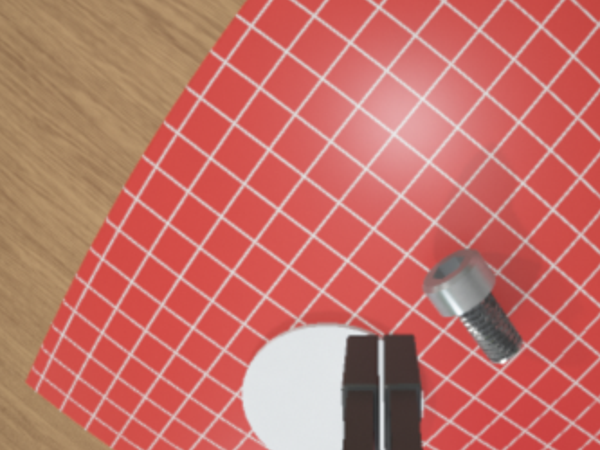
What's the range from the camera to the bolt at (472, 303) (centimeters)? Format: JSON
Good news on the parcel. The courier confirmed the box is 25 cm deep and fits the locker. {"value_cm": 22.3}
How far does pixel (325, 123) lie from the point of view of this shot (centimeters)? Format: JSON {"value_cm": 24.2}
